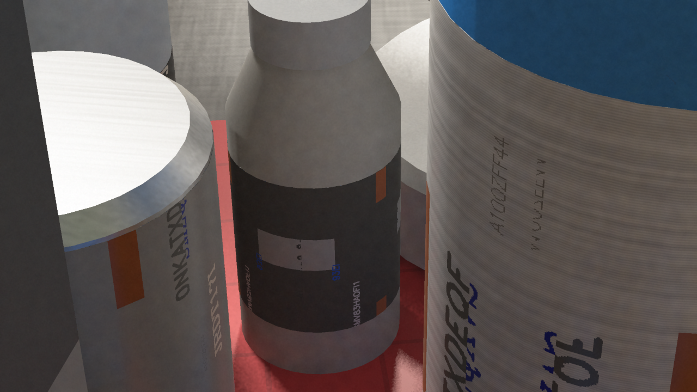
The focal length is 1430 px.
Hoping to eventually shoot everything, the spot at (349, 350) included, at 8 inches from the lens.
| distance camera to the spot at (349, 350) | 15 inches |
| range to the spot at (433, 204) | 10 inches |
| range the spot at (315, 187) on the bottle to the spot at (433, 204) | 4 inches |
